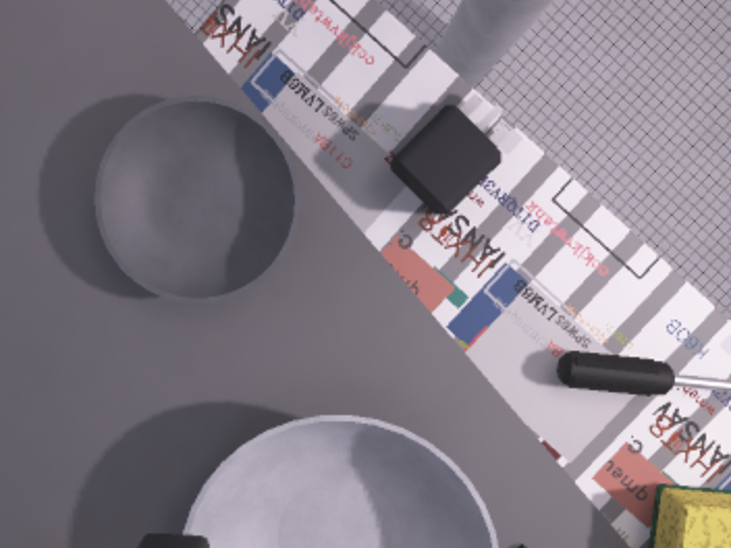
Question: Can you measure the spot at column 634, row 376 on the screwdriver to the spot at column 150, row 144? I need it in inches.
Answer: It's about 11.4 in.

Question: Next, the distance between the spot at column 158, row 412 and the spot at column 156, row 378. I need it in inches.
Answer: Close to 0.8 in.

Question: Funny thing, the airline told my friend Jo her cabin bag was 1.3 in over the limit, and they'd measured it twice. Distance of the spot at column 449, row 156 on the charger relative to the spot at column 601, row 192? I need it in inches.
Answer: Roughly 37 in in a straight line.

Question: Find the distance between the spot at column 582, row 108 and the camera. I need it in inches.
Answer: The camera is 48.3 in from the spot at column 582, row 108.

